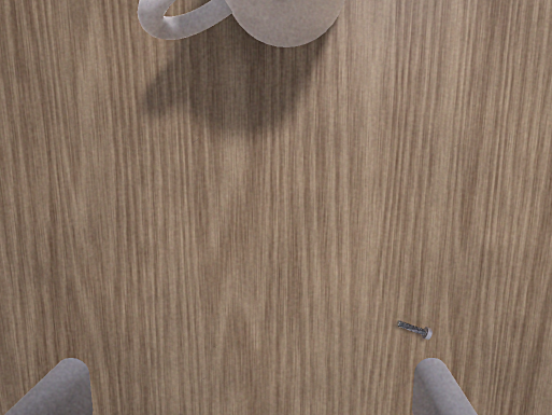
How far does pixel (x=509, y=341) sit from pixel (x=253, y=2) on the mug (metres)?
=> 0.248 m.
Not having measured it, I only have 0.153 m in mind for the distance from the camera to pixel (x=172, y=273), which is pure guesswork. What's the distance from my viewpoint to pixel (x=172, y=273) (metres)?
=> 0.254 m.
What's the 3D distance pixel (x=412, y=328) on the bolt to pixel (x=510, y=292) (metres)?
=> 0.066 m.
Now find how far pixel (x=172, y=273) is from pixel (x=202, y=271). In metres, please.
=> 0.019 m.
